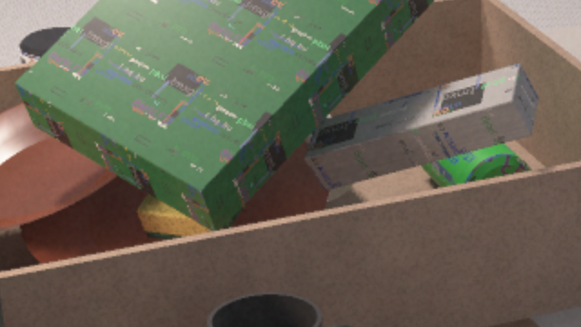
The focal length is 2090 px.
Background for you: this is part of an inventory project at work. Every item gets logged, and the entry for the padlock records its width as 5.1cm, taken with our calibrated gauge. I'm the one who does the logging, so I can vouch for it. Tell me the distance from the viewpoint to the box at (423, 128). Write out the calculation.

Physical size ~ 5.6 cm
Endpoints: (412, 95), (431, 163)
Apparent size = sqrt((431 - 412)**2 + (163 - 95)**2) = 71 px
Distance from the camera = focal length * physical size / apparent size = 2090 * 5.6 / 71 = 164.8 cm
